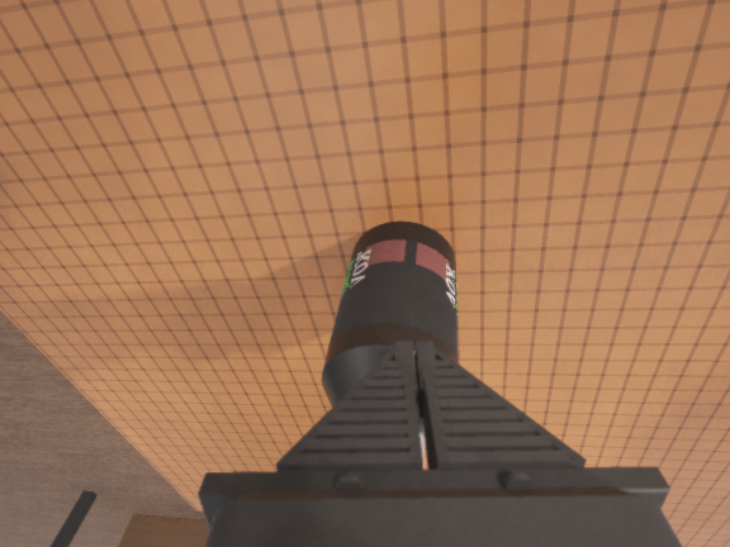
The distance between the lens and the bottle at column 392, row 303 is 6.9 inches.
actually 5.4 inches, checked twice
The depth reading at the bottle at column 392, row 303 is 5.4 inches.
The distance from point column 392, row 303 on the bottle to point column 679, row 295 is 4.8 inches.
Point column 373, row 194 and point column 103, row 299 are 6 inches apart.
